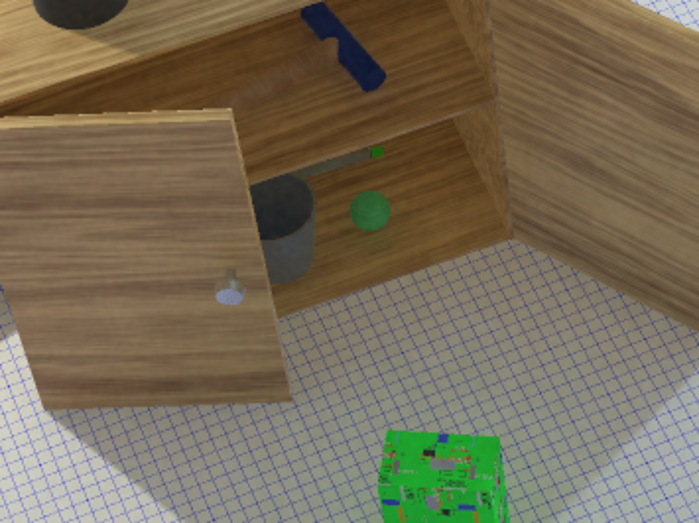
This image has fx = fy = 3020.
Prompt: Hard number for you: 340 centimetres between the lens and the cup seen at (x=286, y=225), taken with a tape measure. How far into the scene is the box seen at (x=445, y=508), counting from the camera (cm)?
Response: It's 300 centimetres away.

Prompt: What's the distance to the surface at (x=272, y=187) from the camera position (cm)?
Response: The camera is 336 centimetres from the surface at (x=272, y=187).

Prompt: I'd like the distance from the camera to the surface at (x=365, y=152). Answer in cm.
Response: The depth is 346 centimetres.

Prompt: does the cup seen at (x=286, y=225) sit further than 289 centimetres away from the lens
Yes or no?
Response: Yes.

